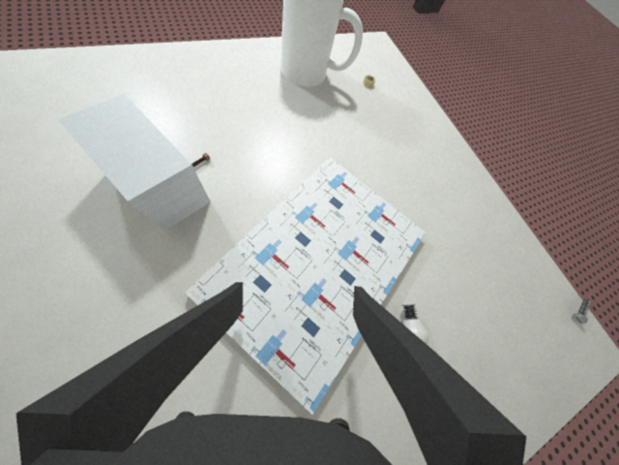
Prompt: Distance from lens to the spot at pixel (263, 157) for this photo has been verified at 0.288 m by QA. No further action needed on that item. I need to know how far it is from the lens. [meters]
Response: 0.288 m

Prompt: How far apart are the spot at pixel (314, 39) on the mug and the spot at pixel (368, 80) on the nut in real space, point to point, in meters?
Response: around 0.121 m

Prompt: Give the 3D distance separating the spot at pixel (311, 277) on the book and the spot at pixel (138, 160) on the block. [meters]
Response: around 0.189 m

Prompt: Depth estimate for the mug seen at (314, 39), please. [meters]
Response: around 0.29 m

